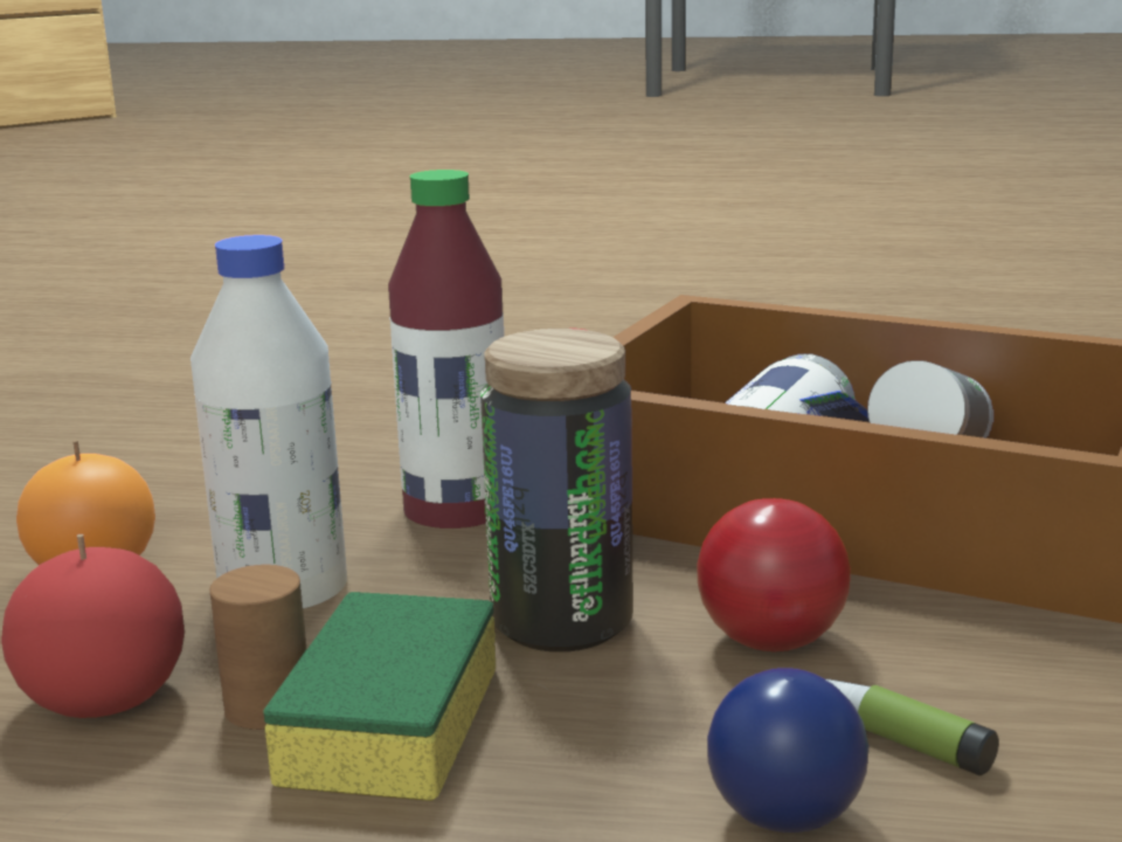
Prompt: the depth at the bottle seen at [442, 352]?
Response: about 734mm

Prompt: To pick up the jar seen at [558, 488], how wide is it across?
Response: about 63mm

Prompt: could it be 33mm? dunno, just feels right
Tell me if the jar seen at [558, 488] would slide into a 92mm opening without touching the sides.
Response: yes

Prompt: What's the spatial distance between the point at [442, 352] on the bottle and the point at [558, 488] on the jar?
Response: about 156mm

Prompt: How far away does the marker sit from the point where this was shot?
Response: about 547mm

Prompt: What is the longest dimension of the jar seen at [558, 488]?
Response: about 142mm

